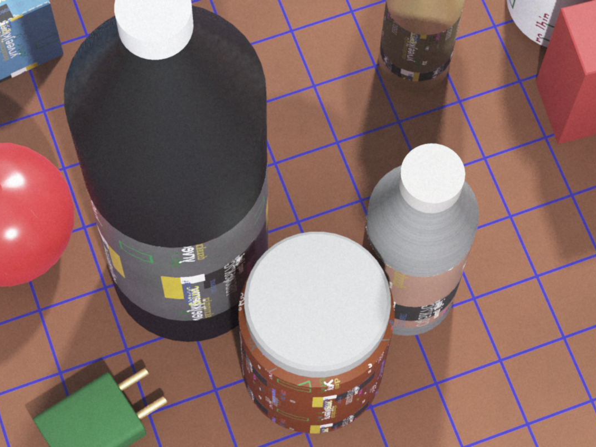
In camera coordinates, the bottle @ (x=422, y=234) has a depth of 802 mm.
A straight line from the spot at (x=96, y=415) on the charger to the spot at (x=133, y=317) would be 63 mm long.
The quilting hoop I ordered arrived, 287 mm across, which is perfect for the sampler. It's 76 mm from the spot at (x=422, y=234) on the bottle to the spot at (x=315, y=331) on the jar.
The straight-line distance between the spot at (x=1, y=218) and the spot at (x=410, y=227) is 244 mm.
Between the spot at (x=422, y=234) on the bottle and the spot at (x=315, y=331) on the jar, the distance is 76 mm.
